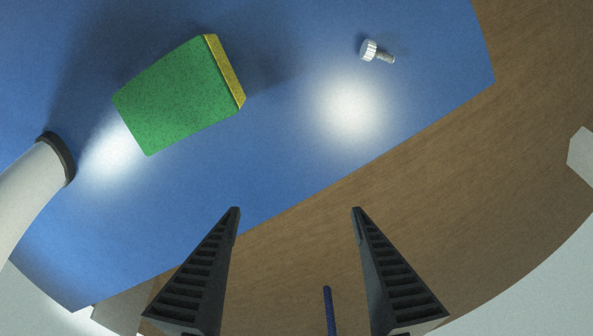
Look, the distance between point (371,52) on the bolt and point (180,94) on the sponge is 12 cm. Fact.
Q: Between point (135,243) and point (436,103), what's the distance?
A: 36.6 cm.
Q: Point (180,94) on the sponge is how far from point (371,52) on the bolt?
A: 12 cm.
